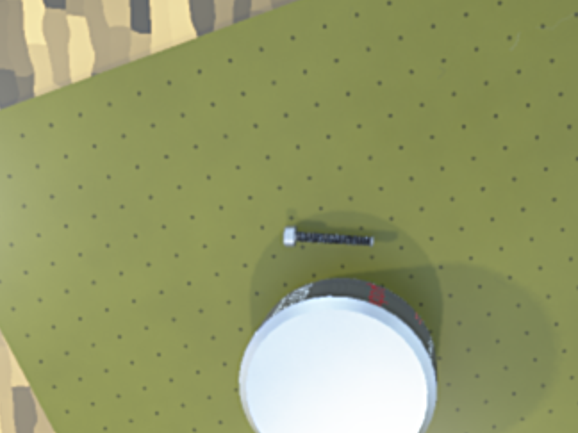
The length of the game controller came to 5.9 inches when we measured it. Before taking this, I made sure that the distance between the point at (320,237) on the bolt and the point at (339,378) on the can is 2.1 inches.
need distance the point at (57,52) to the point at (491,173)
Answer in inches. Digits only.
6.4
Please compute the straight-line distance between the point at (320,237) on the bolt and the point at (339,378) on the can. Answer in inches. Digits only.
2.1
